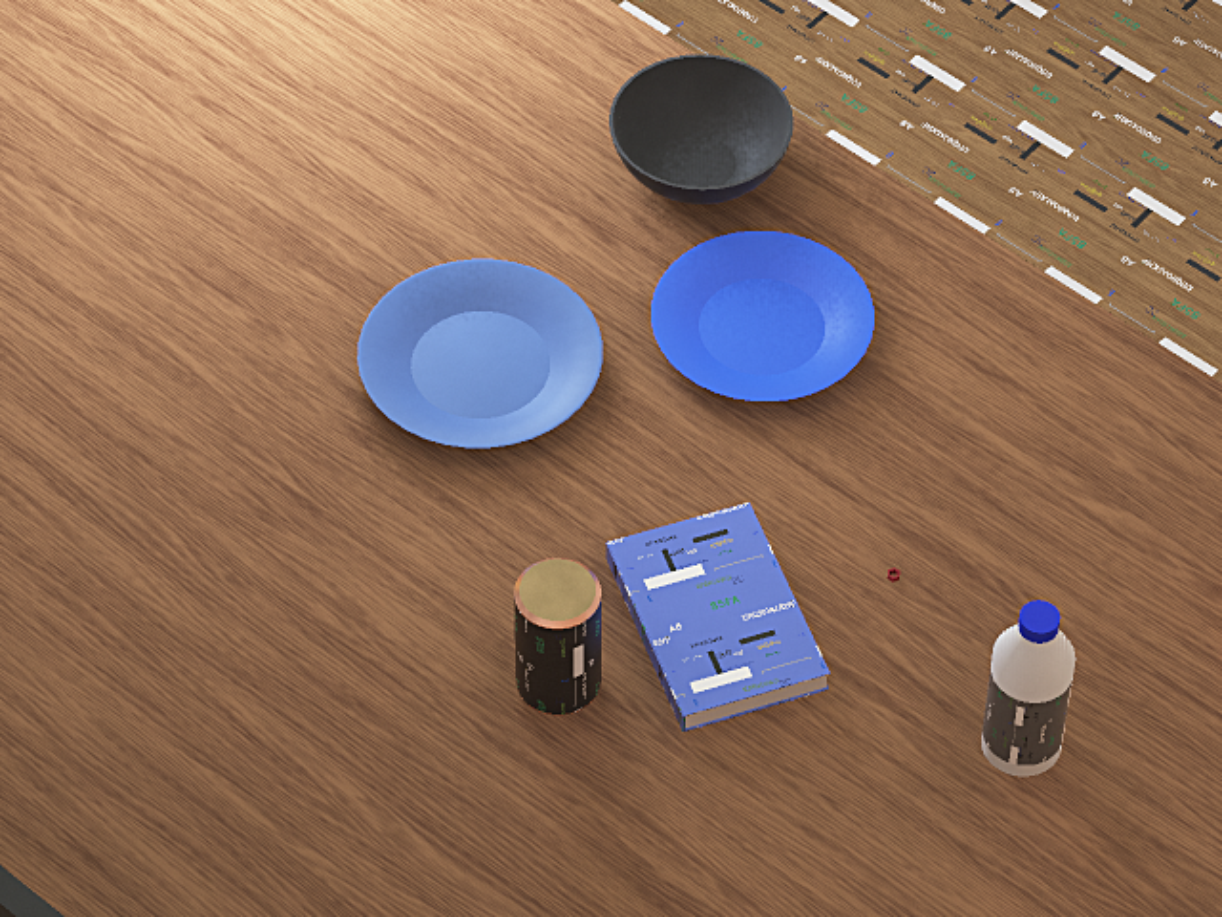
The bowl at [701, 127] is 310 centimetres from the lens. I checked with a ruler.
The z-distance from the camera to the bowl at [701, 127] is 310 centimetres.
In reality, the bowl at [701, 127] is 14 centimetres wide.
